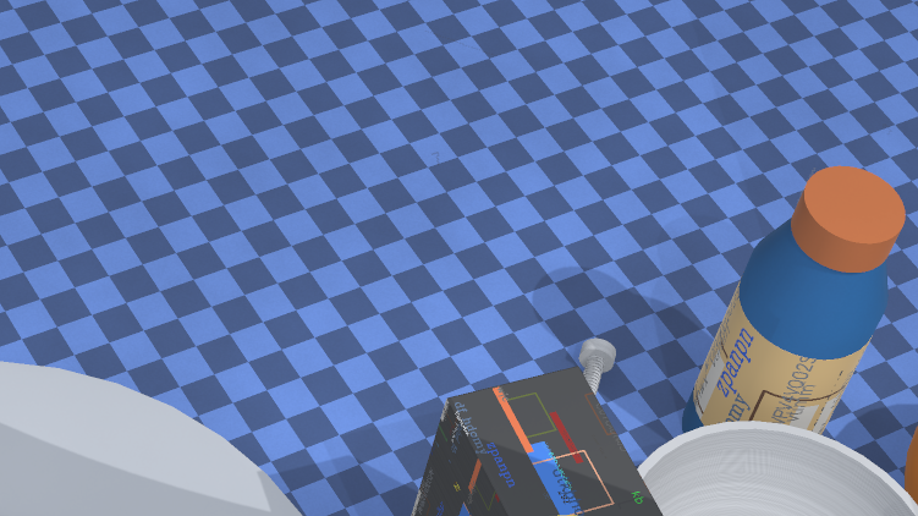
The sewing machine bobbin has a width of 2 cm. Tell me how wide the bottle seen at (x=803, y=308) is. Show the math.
Distance from the camera ~ 70.8 cm
Opposite edges: (737, 285), (867, 343)
Apparent size = sqrt((867 - 737)**2 + (343 - 285)**2) = 142 px
Focal length ~ 2370 px
Physical size = distance from the camera * apparent size / focal length = 70.8 * 142 / 2370 = 4.2 cm
